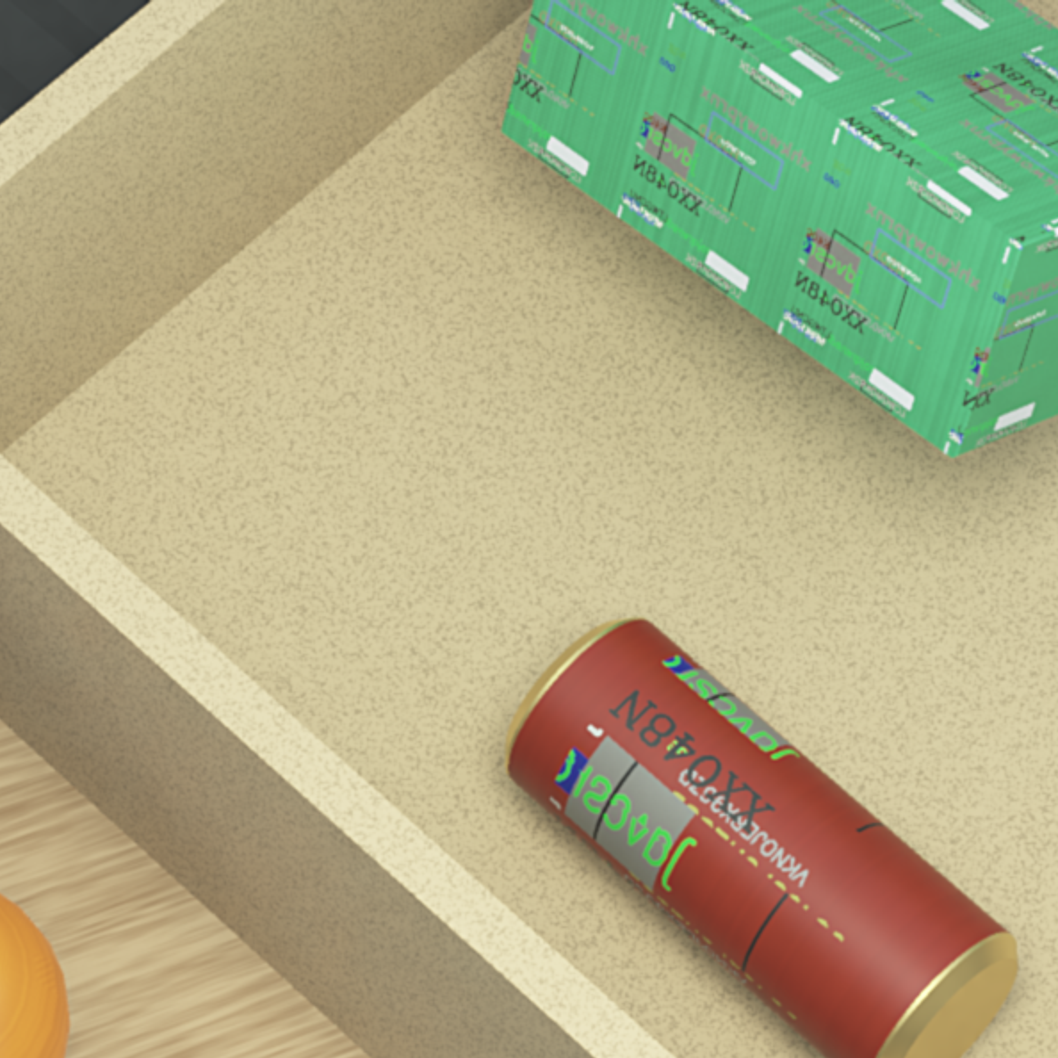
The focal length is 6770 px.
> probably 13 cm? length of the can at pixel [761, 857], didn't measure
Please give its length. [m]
0.14 meters.
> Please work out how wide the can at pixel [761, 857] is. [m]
0.05 meters.
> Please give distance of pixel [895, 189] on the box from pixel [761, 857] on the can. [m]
0.17 meters.
